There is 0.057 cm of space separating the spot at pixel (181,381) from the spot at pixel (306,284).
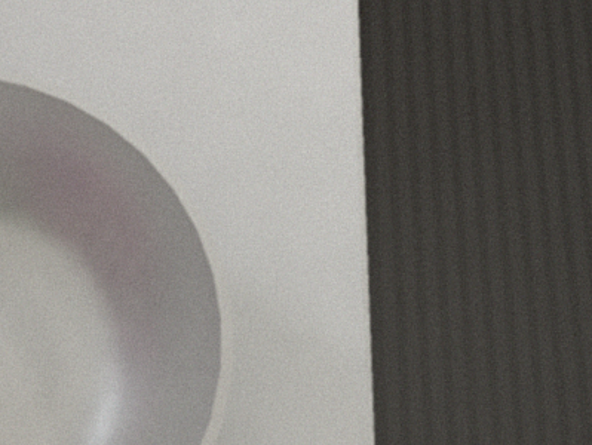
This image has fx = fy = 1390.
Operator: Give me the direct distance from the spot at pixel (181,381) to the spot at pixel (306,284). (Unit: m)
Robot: About 0.057 m, going by the photo. Is 0.057 cm a typo?
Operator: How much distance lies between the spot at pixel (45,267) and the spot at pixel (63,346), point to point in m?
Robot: ~0.024 m.
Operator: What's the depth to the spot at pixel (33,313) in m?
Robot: ~0.386 m.
